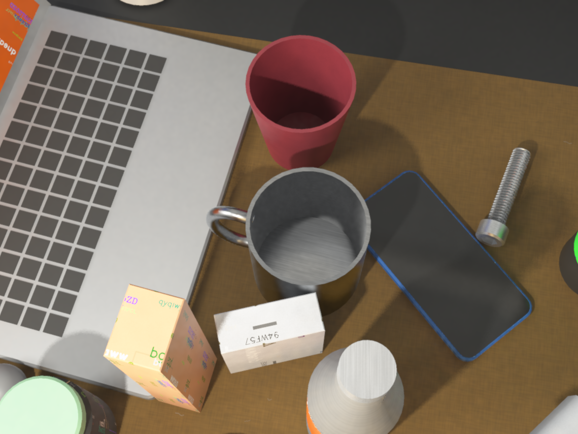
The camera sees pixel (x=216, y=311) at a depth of 66.1 cm.
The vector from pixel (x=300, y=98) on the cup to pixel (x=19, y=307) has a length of 29.1 cm.
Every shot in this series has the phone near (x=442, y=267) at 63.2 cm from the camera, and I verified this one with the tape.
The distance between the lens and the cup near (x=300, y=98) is 66.9 cm.
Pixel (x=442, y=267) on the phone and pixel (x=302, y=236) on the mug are 11.3 cm apart.
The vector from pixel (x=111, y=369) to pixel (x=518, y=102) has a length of 40.1 cm.
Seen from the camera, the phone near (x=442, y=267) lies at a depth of 63.2 cm.
